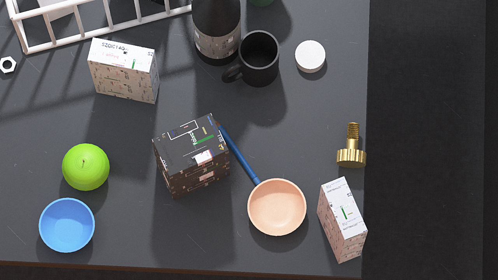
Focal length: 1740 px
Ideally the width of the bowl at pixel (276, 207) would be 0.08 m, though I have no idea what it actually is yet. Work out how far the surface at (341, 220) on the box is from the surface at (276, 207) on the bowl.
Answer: 0.21 m
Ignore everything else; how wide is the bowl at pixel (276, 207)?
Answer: 0.09 m
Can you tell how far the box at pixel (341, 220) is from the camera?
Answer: 2.59 m
